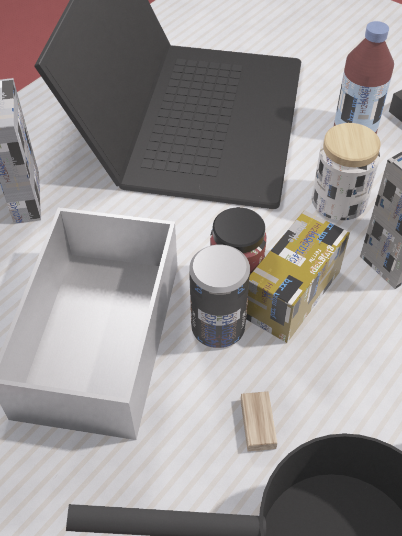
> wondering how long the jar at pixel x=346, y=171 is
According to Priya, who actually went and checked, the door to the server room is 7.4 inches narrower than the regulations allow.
5.1 inches
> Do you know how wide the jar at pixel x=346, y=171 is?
2.9 inches
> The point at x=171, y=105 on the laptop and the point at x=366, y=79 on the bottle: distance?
12 inches
